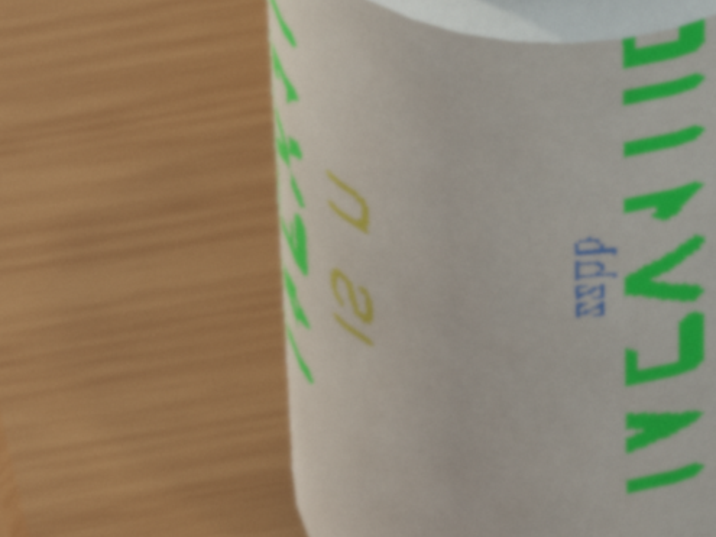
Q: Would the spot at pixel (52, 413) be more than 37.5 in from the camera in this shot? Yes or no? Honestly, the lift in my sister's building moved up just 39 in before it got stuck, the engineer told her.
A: No.
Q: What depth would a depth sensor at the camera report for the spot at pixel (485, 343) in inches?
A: 28.8
